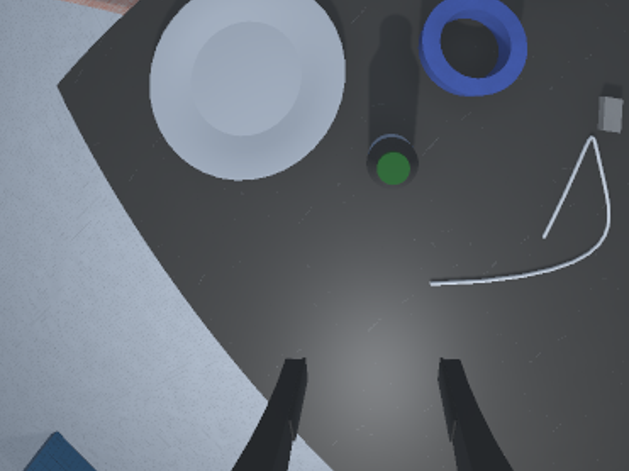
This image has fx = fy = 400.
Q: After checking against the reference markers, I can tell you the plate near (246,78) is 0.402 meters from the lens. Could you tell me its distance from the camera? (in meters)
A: 0.402 metres, as you mentioned.
